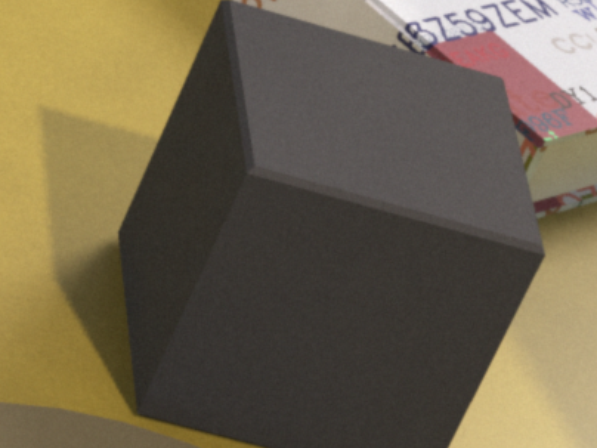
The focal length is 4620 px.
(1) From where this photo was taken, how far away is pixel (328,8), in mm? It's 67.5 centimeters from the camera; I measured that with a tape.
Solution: 675 mm
